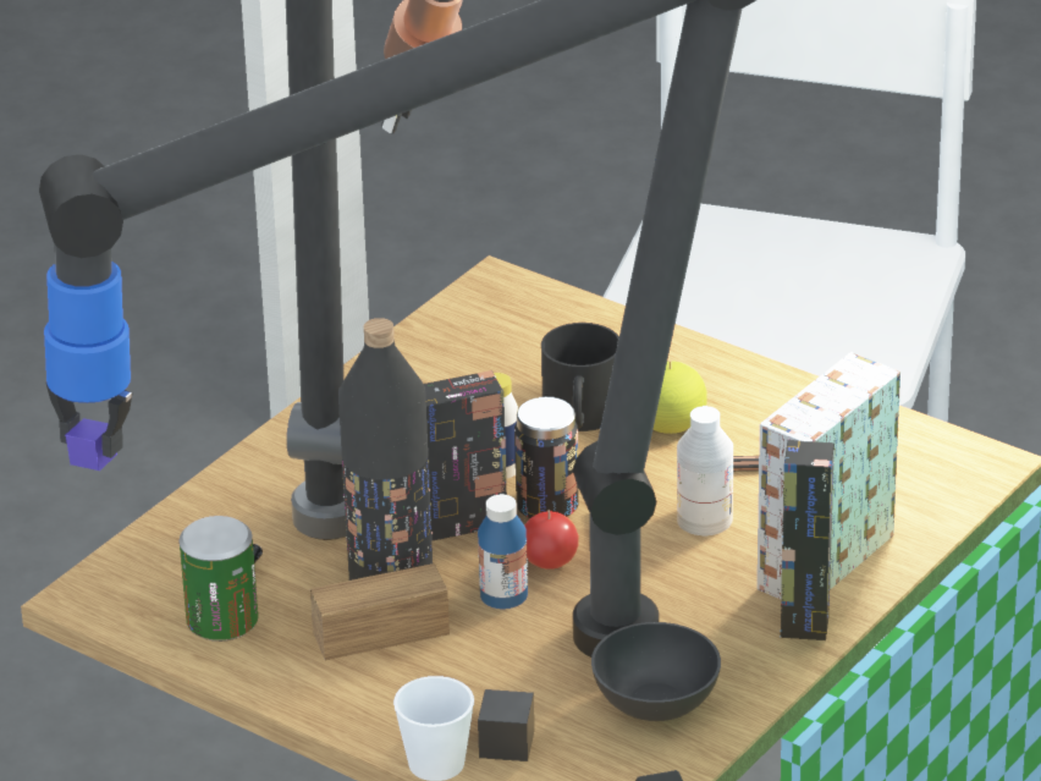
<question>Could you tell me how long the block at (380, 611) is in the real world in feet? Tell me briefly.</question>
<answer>About 0.5 ft.</answer>
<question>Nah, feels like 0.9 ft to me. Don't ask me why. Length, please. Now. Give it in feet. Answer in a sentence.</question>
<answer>It comes to about 0.5 ft.</answer>
